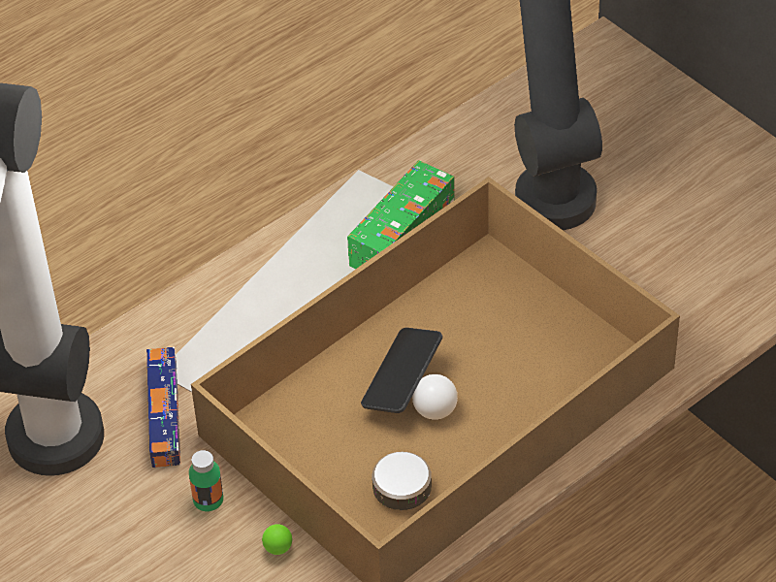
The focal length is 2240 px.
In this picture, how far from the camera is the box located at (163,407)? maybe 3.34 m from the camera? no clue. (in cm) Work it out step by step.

Physical size ≈ 4.3 cm
Opposite edges: (149, 407), (178, 406)
Size in the image = √((178 - 149)² + (407 - 406)²) = 29 px
Distance = focal length · physical size / size in the image = 2240 · 4.3 / 29 = 332.1 cm
